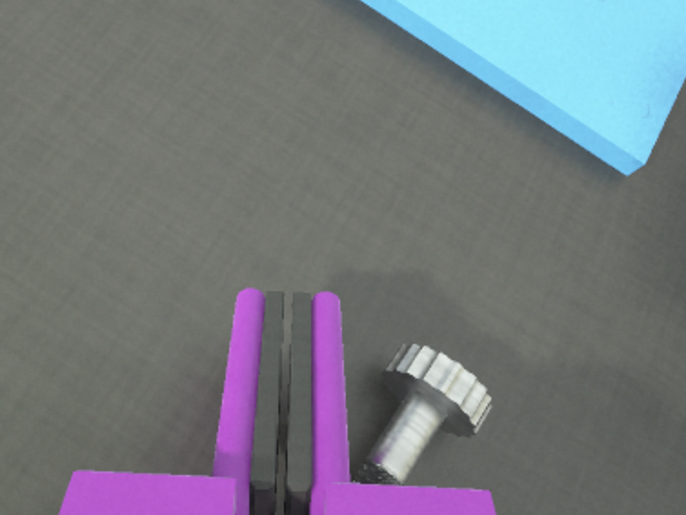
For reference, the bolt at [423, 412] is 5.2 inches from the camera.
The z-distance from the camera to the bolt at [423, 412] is 5.2 inches.
